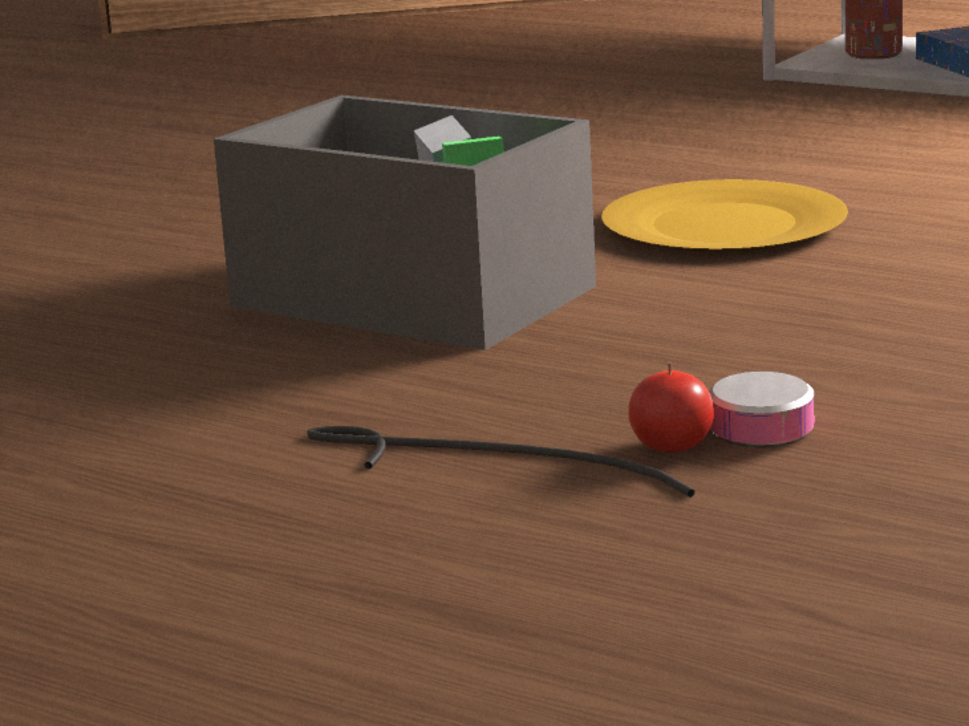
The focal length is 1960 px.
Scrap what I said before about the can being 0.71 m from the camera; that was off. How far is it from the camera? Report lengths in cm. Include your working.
Physical size ~ 7.9 cm
Edges: (713, 409), (813, 409)
Apparent size = 813 - 713 = 100 px
Distance from the camera = focal length * physical size / apparent size = 1960 * 7.9 / 100 = 154.8 cm
